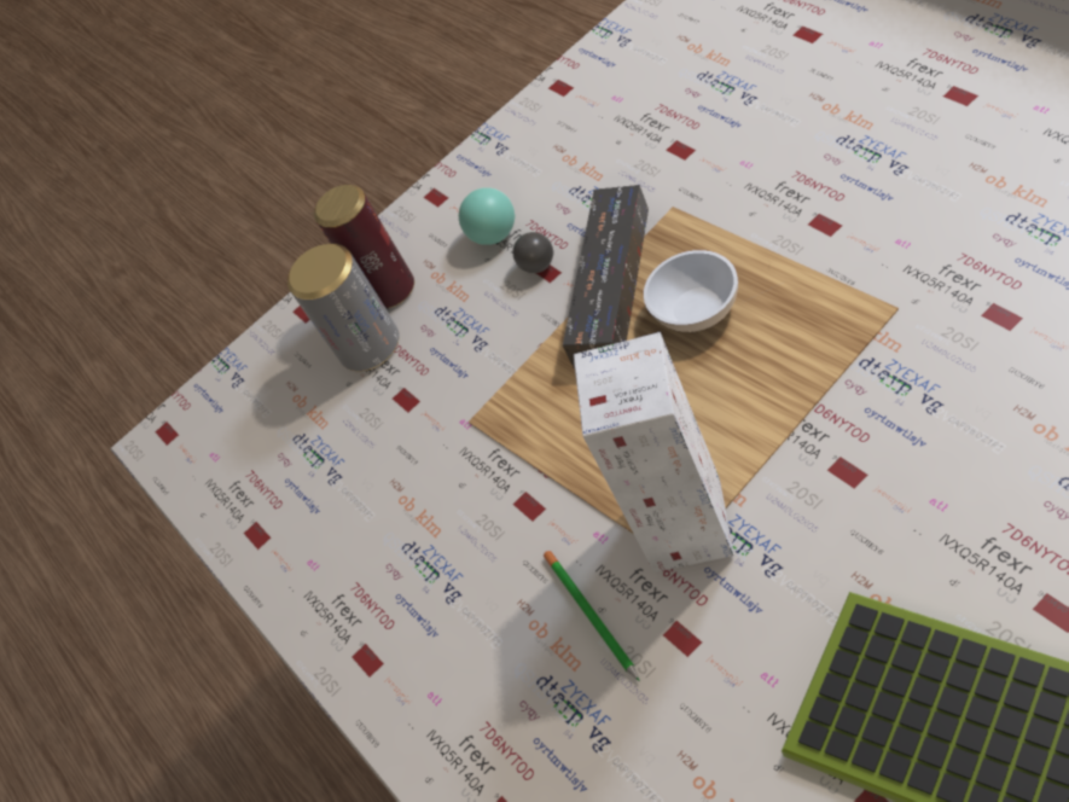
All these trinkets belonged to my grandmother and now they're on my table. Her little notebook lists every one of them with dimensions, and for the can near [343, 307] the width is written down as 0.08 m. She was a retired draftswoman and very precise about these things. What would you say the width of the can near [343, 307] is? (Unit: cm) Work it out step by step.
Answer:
Physical size ≈ 8.0 cm (given)
Answer: 8.0 cm
